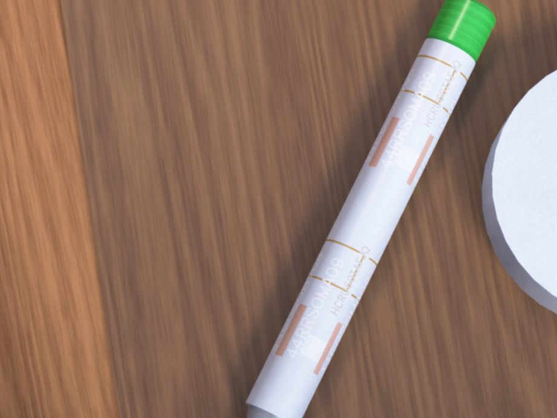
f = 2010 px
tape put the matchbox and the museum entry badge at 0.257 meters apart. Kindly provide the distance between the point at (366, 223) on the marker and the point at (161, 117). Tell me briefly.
They're about 0.06 meters apart.
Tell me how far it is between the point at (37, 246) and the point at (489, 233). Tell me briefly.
My estimate is 0.113 meters.
